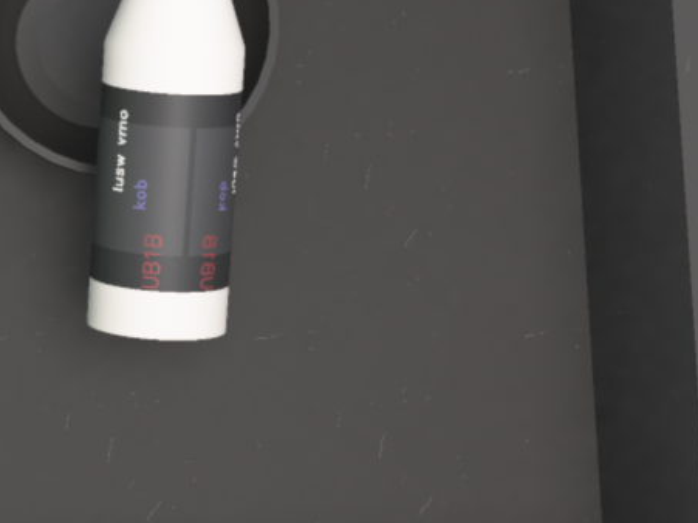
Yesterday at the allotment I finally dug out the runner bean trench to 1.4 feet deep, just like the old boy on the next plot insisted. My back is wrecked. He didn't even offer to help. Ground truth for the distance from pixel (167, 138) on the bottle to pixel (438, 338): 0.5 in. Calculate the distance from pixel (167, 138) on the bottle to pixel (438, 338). 0.5 in can't be right. It looks like about 0.5 feet.
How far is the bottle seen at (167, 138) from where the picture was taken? 4.3 feet
